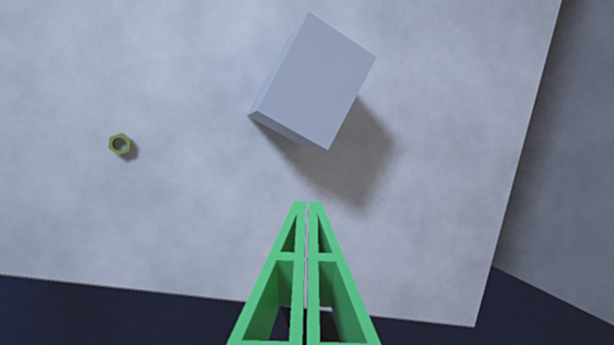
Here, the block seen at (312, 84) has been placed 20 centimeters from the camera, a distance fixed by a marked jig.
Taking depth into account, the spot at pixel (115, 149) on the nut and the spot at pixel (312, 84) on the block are 14 centimeters apart.
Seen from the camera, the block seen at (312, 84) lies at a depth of 20 centimeters.
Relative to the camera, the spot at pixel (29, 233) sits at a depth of 23 centimeters.
